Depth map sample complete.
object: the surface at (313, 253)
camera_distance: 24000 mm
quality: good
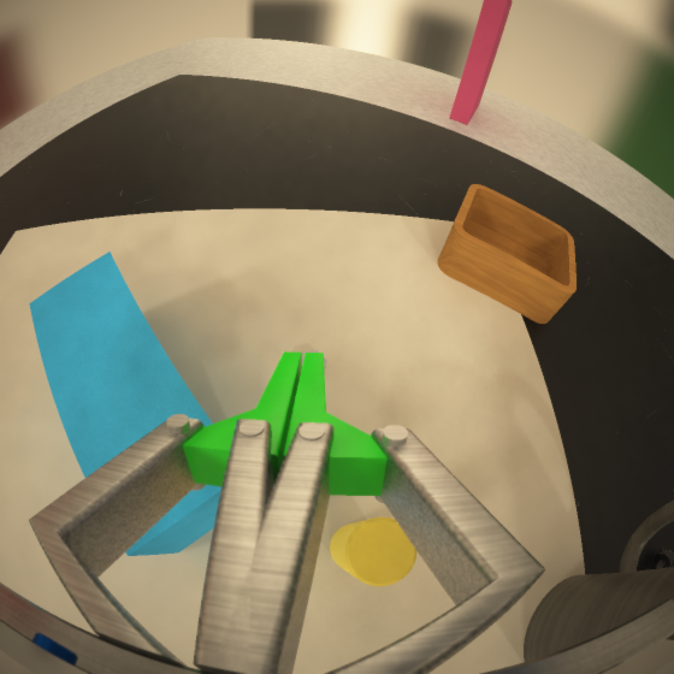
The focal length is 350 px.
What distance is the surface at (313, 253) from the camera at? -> 24000 mm can't be right. It looks like about 222 mm.
